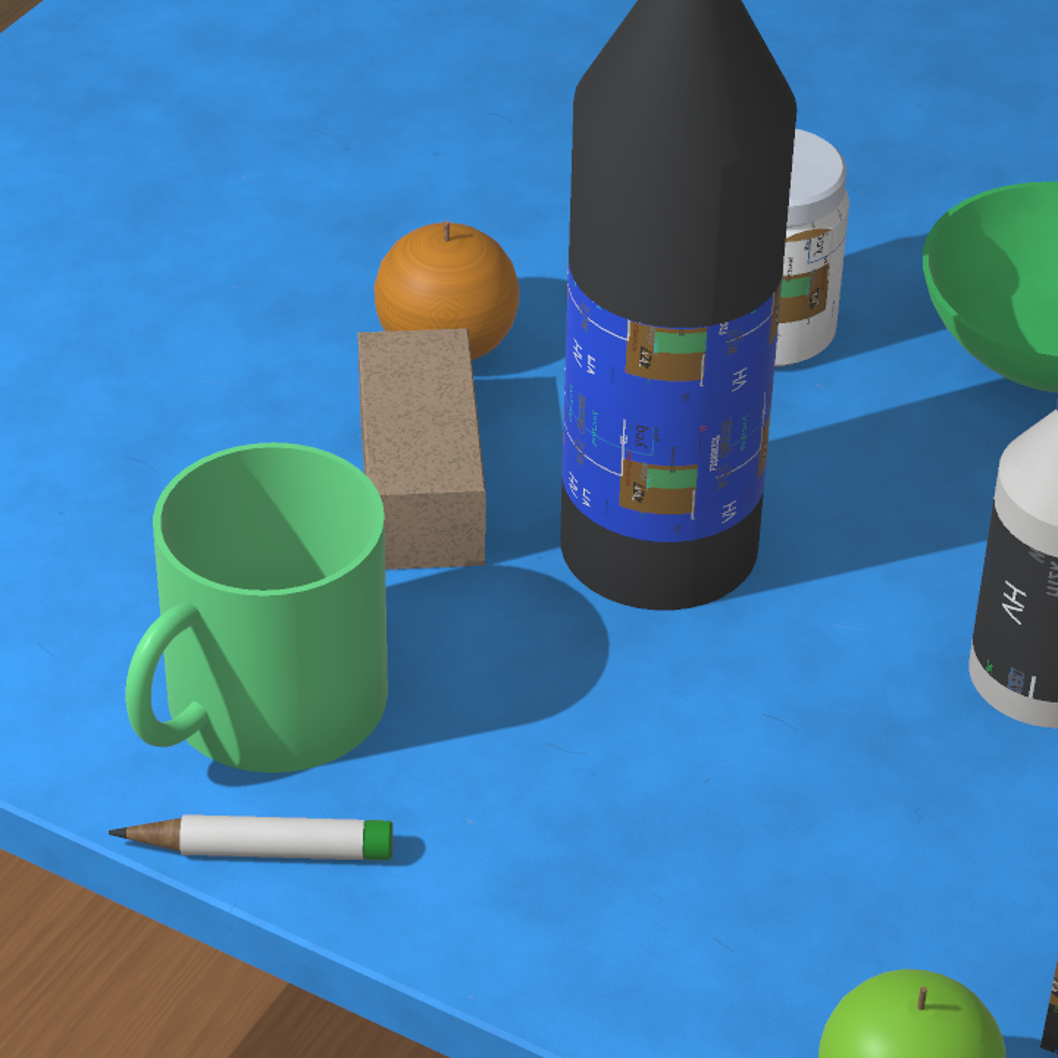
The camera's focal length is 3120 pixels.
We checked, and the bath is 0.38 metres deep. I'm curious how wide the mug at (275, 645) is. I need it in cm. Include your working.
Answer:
Distance ~ 124.1 cm
Endpoints: (159, 589), (385, 625)
Apparent size = sqrt((385 - 159)**2 + (625 - 589)**2) = 229 px
True size = distance * apparent size / focal length = 124.1 * 229 / 3120 = 9.1 cm
